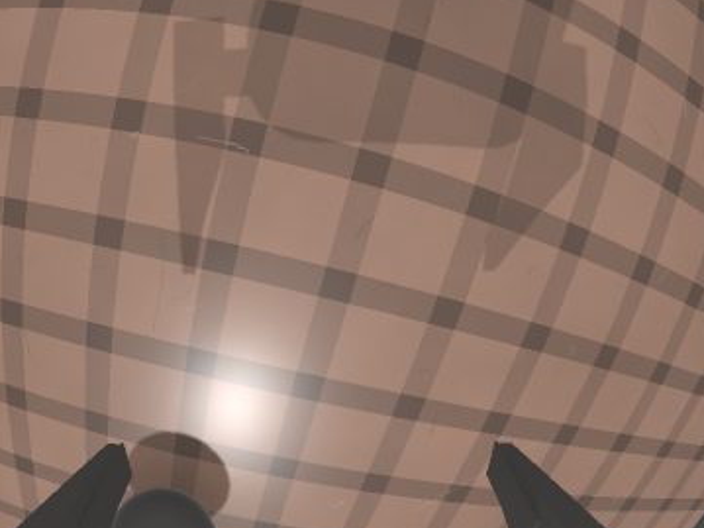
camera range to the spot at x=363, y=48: 11 centimeters.
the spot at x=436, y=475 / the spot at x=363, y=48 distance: 14 centimeters.
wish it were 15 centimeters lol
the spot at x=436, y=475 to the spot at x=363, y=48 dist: 14 centimeters.
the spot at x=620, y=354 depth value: 15 centimeters.
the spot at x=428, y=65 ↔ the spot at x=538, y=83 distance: 3 centimeters.
